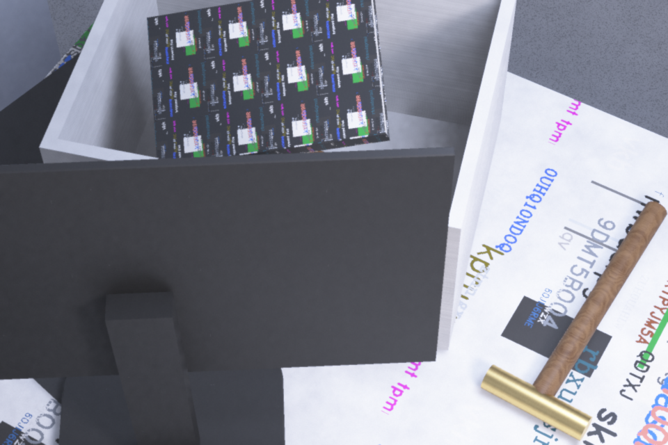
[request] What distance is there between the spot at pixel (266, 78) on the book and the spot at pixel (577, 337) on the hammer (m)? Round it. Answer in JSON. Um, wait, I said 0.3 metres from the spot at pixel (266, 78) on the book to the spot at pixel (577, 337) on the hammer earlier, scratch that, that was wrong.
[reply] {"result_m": 0.4}
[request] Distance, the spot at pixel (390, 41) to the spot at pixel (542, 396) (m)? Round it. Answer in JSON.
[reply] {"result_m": 0.4}
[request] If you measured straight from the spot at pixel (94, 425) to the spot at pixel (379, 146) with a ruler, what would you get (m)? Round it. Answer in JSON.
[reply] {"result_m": 0.4}
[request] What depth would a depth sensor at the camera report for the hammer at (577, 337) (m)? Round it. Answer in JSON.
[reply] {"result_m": 1.5}
